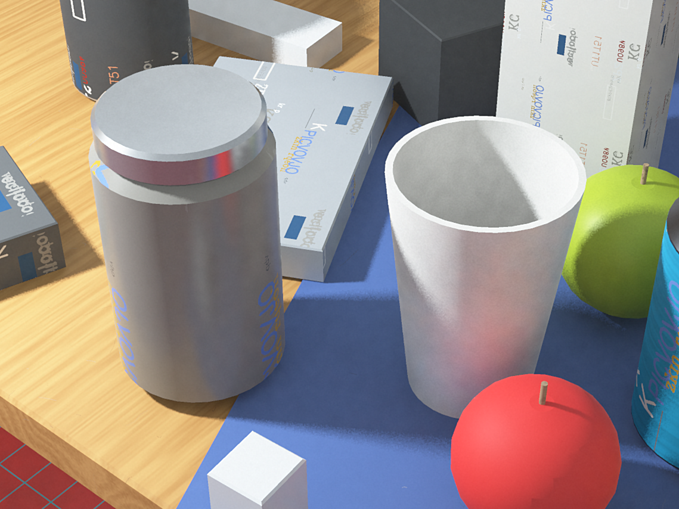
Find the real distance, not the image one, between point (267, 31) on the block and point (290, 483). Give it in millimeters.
Roughly 381 millimeters.
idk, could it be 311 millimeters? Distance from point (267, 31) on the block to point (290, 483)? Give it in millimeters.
It's about 381 millimeters.
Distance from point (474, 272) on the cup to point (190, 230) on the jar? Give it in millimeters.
112 millimeters
